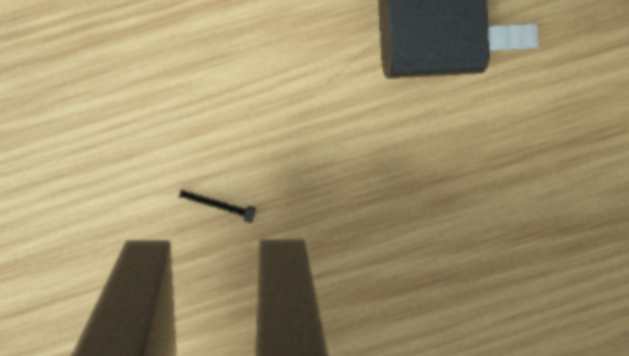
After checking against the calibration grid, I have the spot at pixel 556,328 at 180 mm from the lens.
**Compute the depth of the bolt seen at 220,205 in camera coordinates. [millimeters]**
166

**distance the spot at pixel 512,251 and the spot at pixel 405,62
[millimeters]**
51

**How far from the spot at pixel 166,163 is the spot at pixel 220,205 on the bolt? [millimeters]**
15

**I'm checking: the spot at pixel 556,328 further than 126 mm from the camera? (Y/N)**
Y

